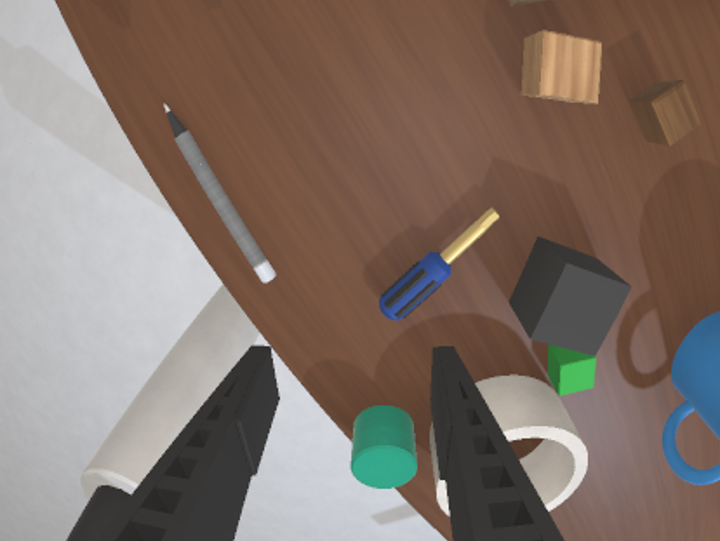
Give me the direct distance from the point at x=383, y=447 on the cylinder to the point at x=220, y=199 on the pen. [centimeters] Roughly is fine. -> 16
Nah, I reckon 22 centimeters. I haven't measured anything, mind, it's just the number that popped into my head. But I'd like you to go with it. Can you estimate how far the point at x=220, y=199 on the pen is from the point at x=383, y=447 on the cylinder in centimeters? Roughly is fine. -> 16
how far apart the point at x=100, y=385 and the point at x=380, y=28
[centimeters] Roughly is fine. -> 125
